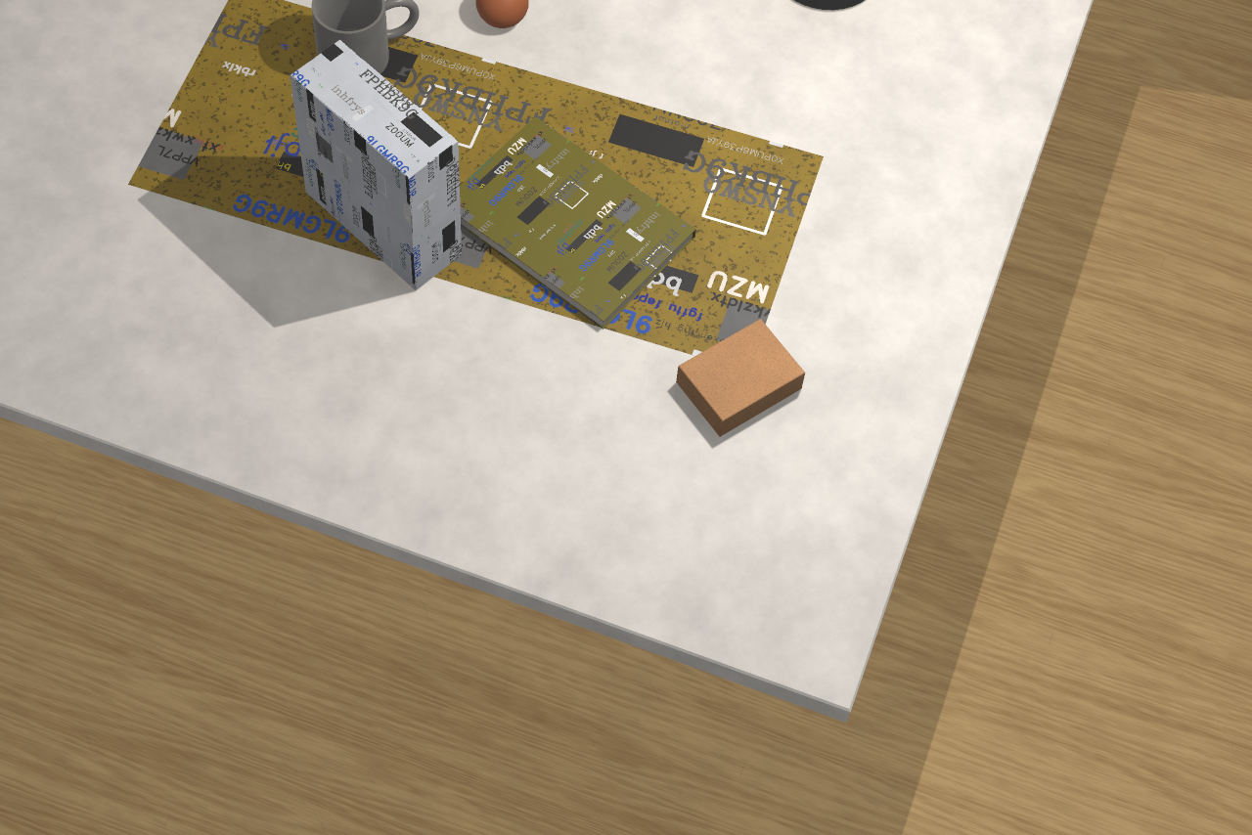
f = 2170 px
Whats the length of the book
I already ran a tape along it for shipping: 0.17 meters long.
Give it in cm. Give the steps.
Physical size ≈ 17.0 cm (given)
No estimate is needed, so the answer is 17.0 cm.
